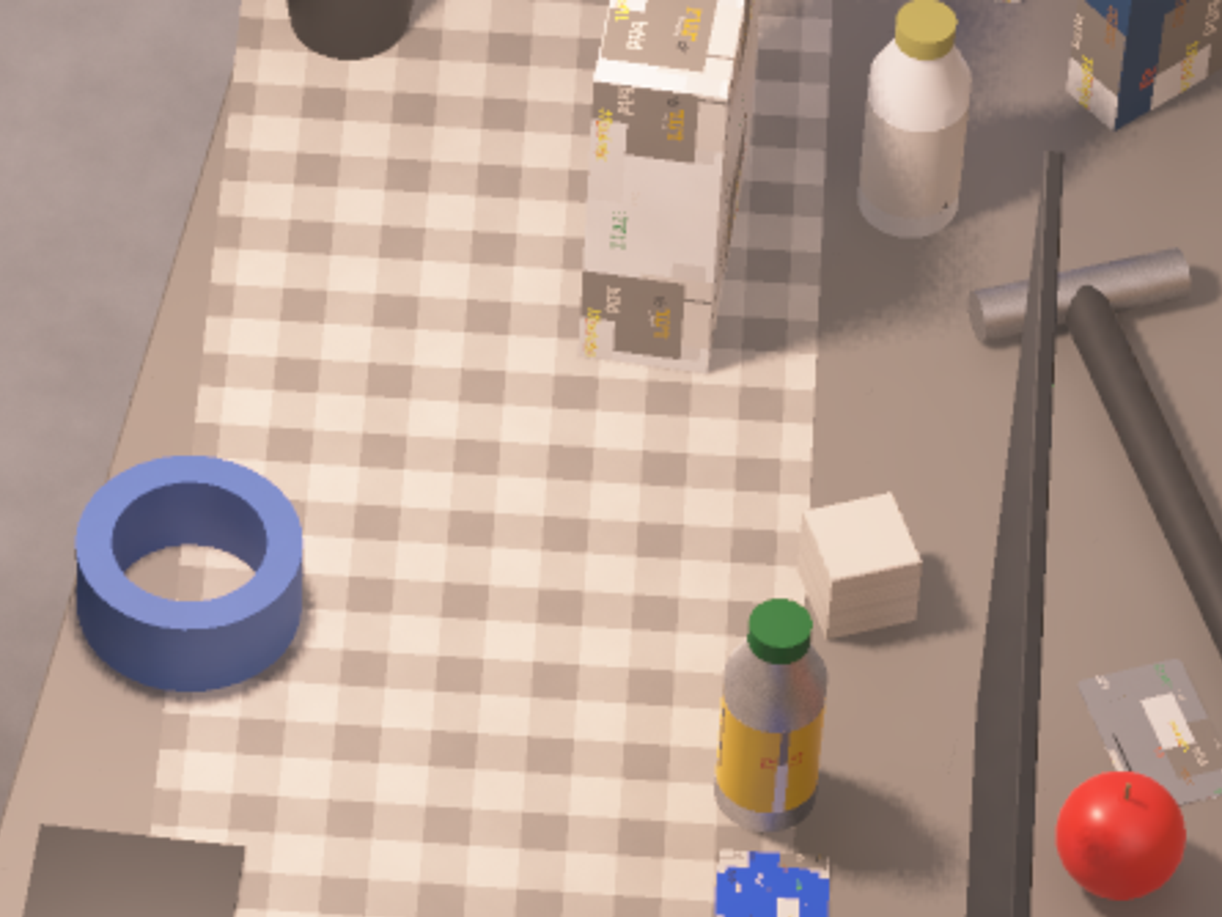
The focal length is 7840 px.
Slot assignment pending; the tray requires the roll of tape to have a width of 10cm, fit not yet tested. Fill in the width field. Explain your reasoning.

Distance ≈ 380.2 cm
Edges: (78, 573), (300, 573)
Size in the image = 300 − 78 = 222 px
Actual size = distance × size in the image ÷ focal length = 380.2 × 222 ÷ 7840 = 10.8 cm
